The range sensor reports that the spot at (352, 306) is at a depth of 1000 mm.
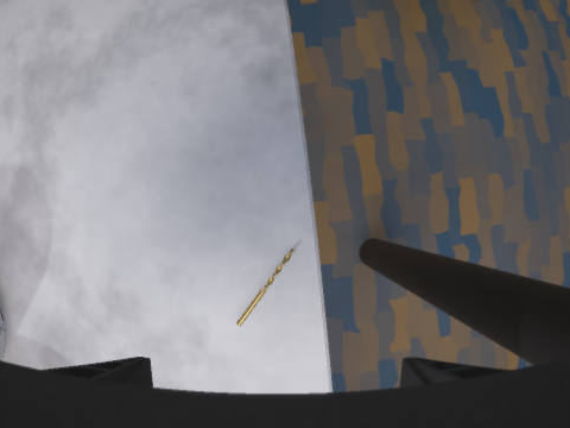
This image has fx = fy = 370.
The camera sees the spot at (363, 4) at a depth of 1001 mm.
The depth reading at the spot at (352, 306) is 1000 mm.
